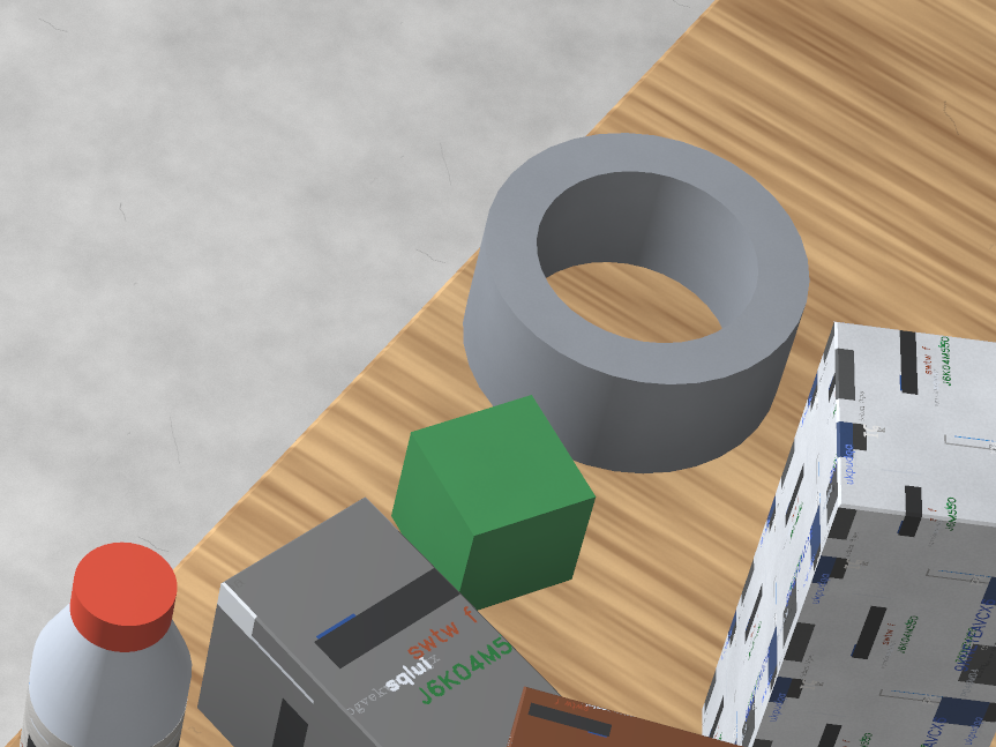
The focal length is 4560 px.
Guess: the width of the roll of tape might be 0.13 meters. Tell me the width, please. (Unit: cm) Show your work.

Depth ≈ 152.5 cm
Edges: (479, 251), (789, 355)
Size in the image = √((789 - 479)² + (355 - 251)²) = 327 px
Physical size = depth × size in the image / focal length = 152.5 × 327 / 4560 = 10.9 cm
